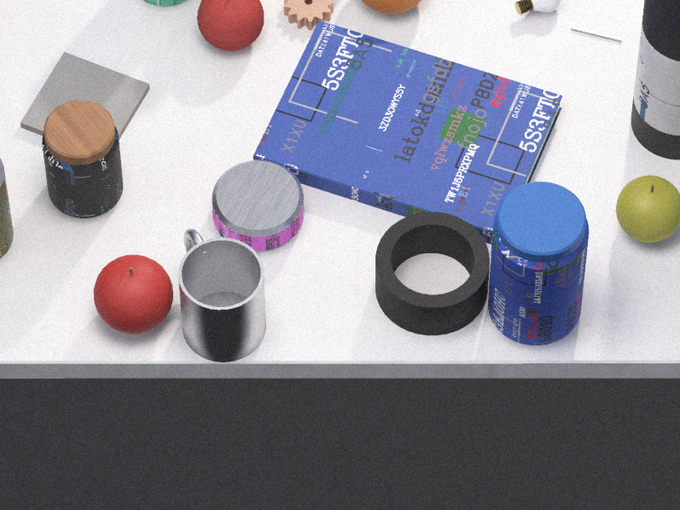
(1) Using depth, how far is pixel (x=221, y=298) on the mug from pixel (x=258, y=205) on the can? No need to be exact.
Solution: approx. 0.1 m
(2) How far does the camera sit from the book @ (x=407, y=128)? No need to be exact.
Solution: approx. 3.3 m
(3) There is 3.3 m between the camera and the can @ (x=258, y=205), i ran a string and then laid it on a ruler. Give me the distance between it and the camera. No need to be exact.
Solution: 3.3 m
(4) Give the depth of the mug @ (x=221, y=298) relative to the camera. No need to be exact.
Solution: approx. 3.3 m
